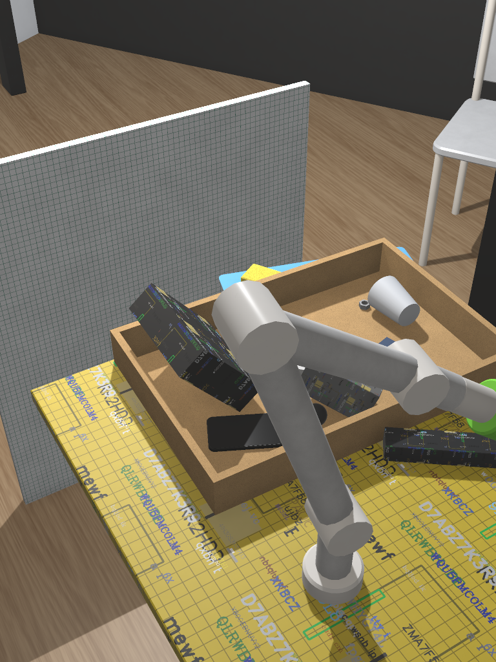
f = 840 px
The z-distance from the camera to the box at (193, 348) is 1326 millimetres.
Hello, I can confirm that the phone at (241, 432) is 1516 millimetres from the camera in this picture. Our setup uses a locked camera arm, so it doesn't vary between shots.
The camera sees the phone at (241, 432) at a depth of 1516 millimetres.
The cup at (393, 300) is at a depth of 1723 millimetres.
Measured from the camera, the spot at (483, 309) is 2214 millimetres away.
